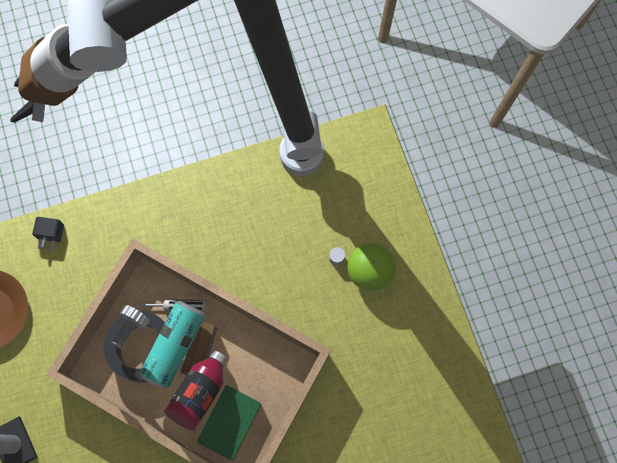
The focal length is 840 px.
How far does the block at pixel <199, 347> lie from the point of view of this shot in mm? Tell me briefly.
The block at pixel <199, 347> is at a depth of 1383 mm.
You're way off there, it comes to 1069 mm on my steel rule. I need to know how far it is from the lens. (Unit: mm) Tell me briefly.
The camera sees the block at pixel <199, 347> at a depth of 1069 mm.
